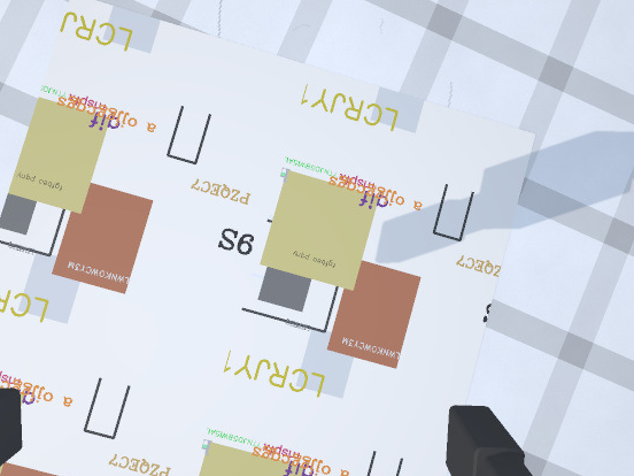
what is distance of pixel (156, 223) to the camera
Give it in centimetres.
20.3
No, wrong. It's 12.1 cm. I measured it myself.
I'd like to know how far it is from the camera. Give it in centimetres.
12.1
